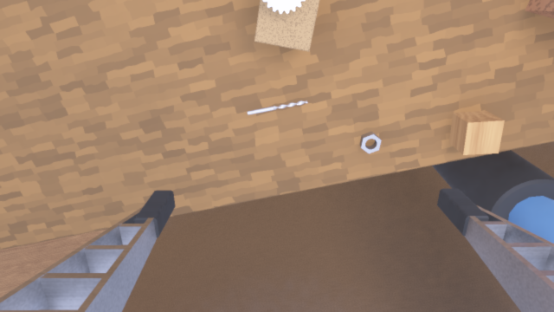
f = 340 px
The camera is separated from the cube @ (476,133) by 13 inches.
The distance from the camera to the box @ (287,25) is 10.6 inches.
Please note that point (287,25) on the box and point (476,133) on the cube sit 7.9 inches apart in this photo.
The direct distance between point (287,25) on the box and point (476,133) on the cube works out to 7.9 inches.
